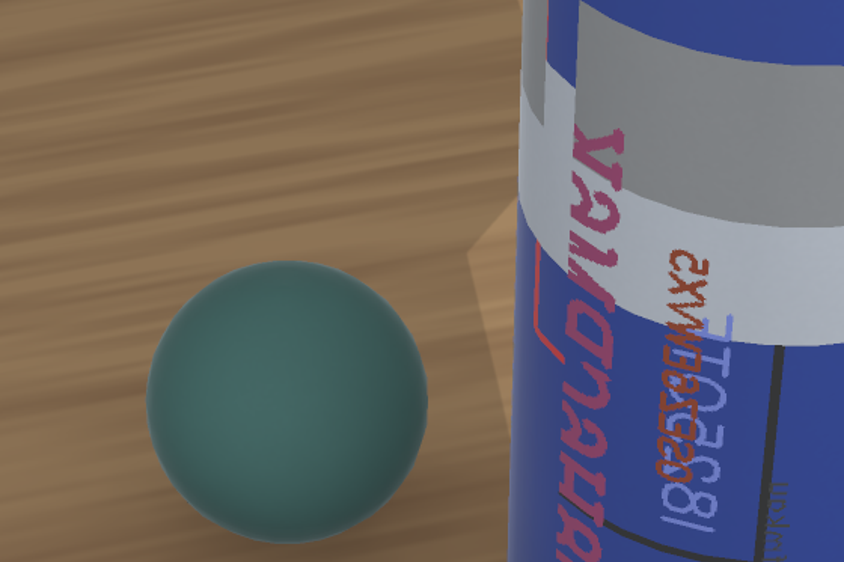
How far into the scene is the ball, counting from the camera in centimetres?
34.7 centimetres
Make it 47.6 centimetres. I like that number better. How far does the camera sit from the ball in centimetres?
34.7 centimetres
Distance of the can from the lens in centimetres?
27.3 centimetres
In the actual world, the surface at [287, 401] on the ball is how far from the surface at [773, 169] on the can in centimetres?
9.2 centimetres
